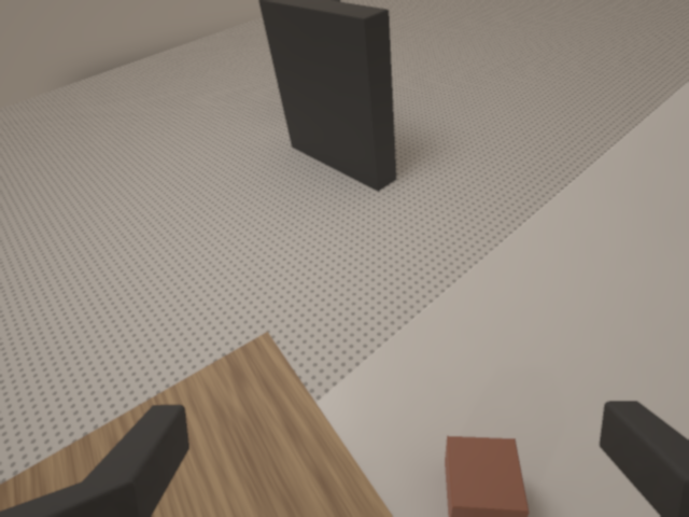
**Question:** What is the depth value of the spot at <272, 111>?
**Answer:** 2800 millimetres

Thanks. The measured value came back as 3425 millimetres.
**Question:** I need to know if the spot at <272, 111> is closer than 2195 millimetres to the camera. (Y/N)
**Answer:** N

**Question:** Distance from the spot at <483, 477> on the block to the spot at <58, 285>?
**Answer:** 2487 millimetres

